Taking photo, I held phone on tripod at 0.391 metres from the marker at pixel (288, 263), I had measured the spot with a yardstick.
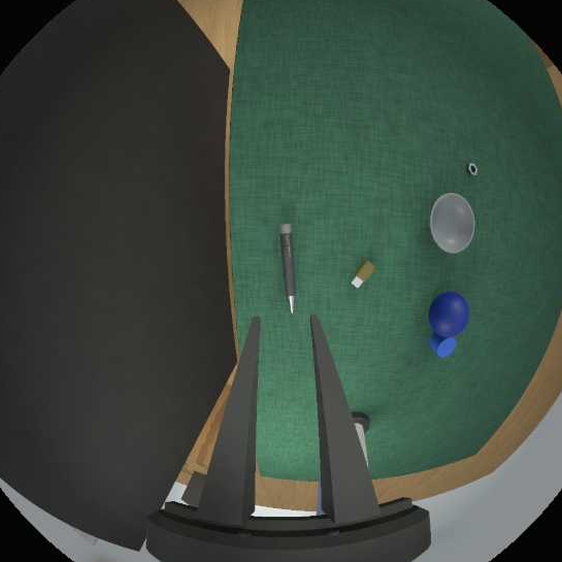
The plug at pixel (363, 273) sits 0.378 metres from the camera.
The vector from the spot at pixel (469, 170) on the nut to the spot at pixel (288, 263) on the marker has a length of 0.434 metres.
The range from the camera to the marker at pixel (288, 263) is 0.391 metres.
